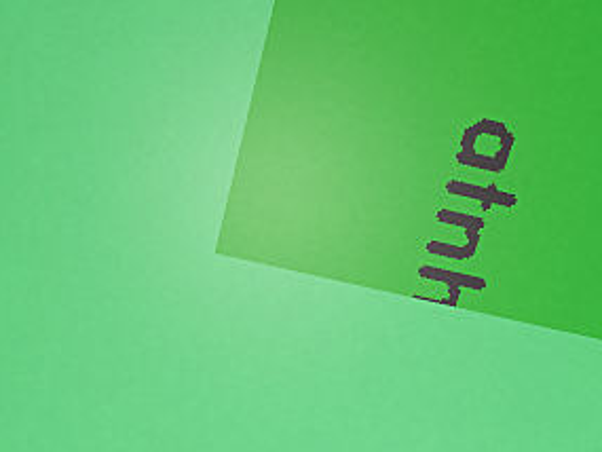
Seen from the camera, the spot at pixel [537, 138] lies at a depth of 0.183 meters.
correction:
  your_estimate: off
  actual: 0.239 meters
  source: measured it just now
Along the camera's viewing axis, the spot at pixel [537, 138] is 0.239 meters out.
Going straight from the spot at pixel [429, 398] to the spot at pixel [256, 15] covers 0.129 meters.
